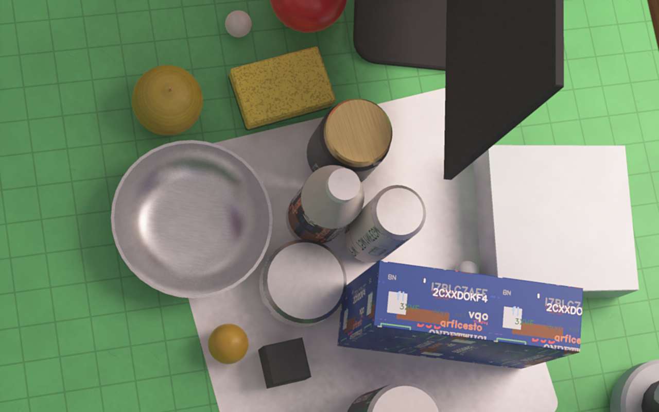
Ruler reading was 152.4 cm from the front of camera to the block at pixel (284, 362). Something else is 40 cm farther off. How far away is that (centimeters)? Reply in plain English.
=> That would be 192.4 cm.
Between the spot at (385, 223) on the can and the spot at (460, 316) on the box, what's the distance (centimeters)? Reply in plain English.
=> I get 13.5 cm.
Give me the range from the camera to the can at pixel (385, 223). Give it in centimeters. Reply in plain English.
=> It's 146.5 cm away.
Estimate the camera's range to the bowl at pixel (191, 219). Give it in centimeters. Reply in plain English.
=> The depth is 158.3 cm.
